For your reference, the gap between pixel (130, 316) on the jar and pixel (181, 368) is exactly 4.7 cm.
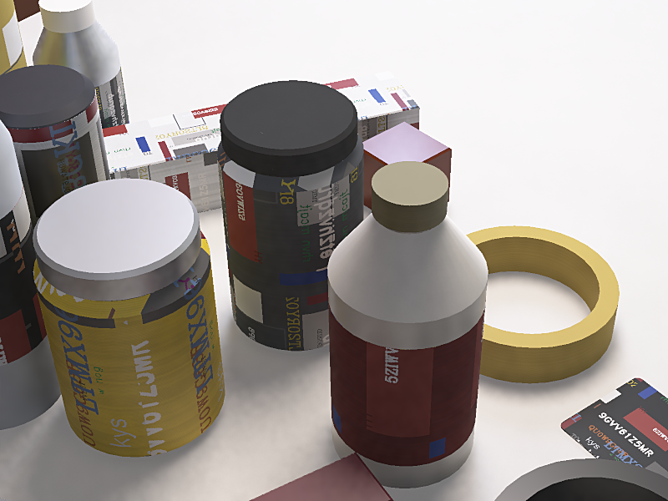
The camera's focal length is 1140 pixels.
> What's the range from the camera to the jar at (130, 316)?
51.6 cm.
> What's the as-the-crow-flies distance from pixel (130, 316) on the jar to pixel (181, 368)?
4.7 cm.
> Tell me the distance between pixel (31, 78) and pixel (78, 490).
21.3 cm.
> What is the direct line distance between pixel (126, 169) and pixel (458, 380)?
28.1 cm.
